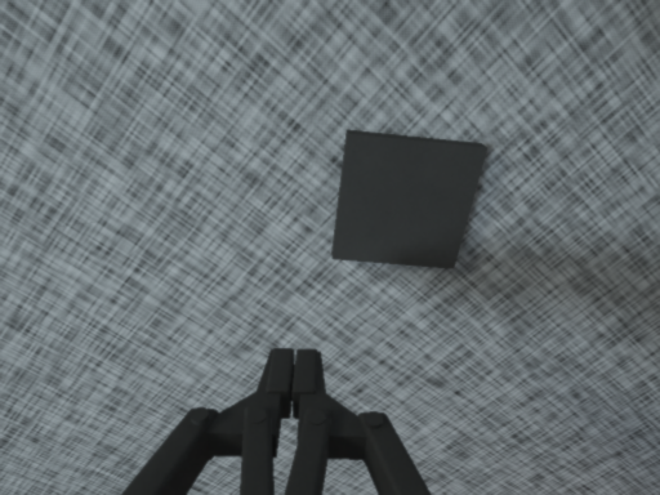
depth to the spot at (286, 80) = 6.8 in
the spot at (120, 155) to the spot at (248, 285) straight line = 3.3 in
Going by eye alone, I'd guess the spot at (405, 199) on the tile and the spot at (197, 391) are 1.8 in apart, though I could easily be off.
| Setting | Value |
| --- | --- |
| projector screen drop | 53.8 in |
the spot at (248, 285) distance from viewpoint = 8.6 in
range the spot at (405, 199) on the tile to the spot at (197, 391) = 6.5 in
